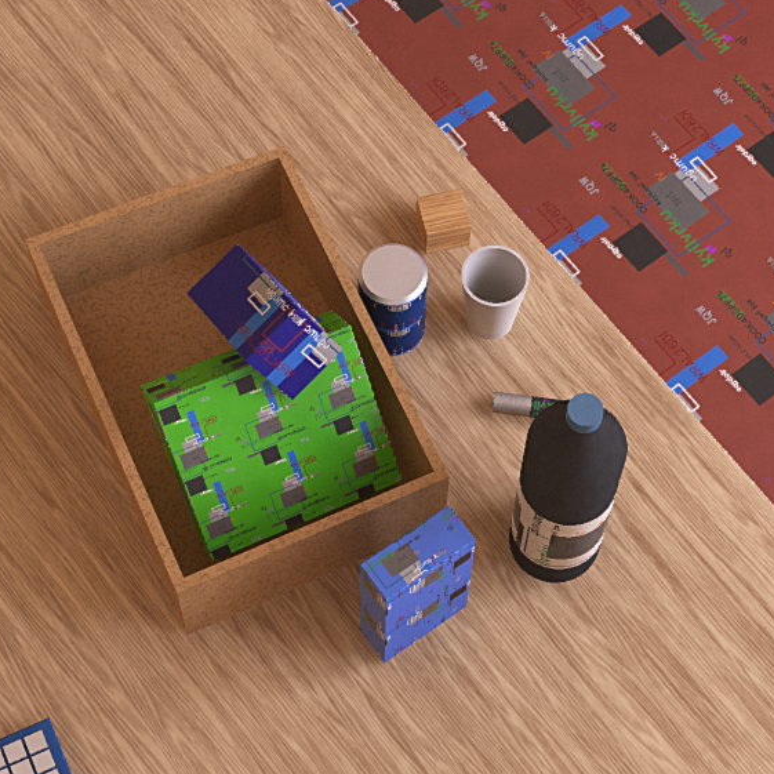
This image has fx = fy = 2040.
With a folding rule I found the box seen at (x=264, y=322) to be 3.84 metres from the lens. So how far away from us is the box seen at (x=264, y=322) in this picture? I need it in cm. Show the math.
Depth = 384.0 cm (as stated)
Answer: 384.0 cm
